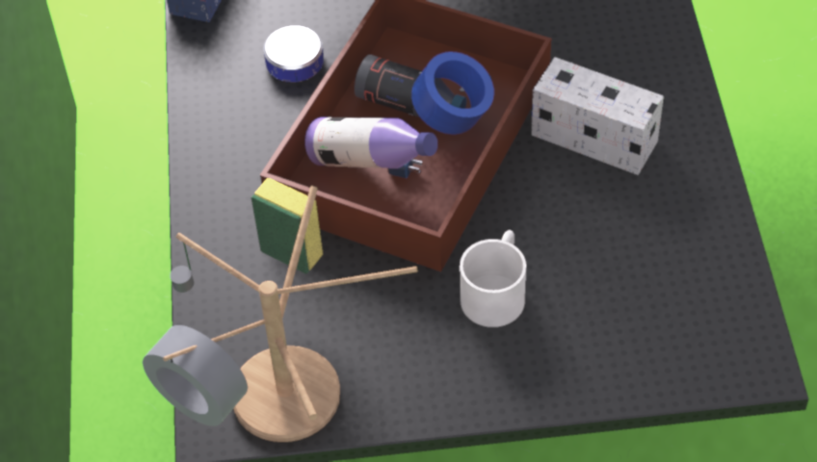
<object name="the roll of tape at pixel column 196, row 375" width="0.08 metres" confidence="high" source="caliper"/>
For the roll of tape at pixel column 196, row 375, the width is 0.08 metres.
